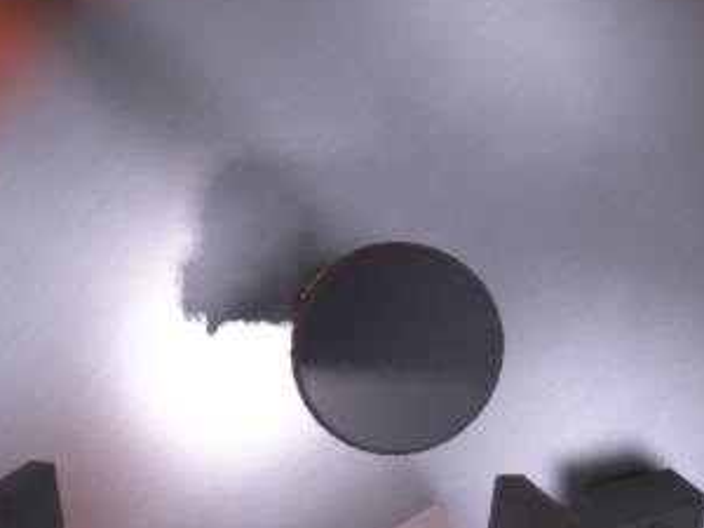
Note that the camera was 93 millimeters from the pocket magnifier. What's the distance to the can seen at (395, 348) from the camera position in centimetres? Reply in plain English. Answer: Estimated at 18.5 cm.
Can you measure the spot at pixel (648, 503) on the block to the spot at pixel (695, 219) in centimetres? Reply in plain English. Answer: ~15 cm
